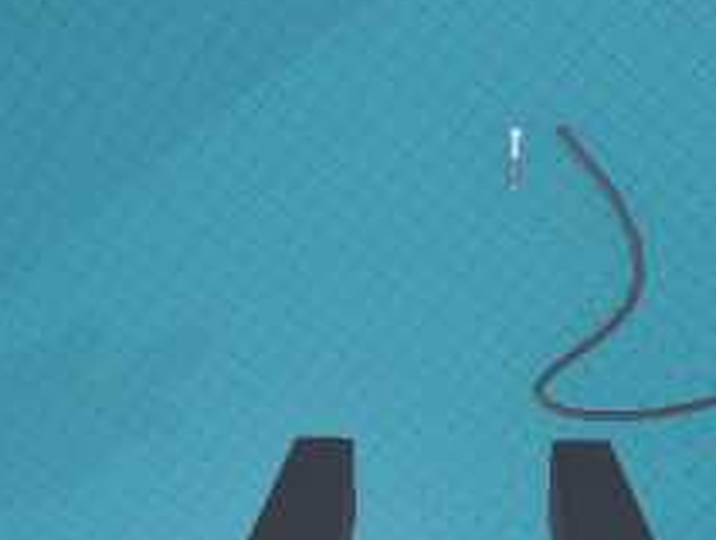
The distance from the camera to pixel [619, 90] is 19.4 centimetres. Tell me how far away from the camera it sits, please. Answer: 19.4 centimetres
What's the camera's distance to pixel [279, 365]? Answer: 23.7 centimetres
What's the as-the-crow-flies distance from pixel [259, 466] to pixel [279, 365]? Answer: 3.6 centimetres
